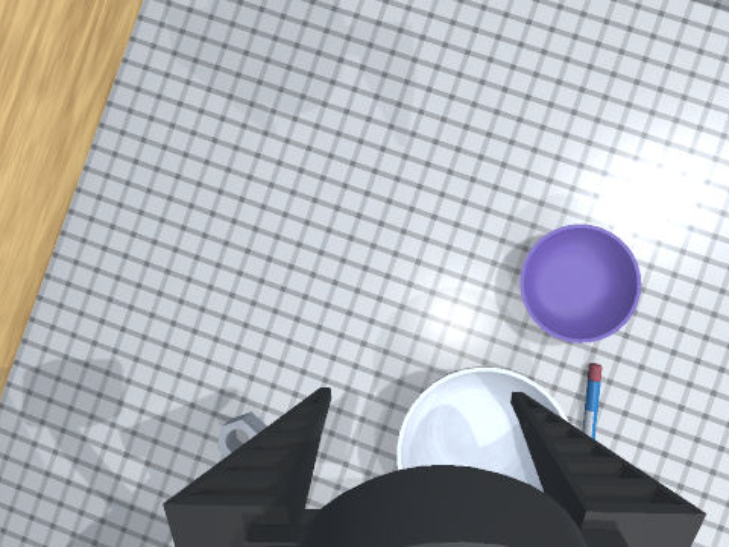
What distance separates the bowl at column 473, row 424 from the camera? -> 0.282 metres
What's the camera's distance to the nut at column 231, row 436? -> 0.308 metres
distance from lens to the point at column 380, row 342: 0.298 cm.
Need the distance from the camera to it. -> Roughly 0.298 metres. The 0.298 cm figure must have the wrong number or unit.
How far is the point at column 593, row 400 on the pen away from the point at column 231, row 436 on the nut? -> 0.304 metres
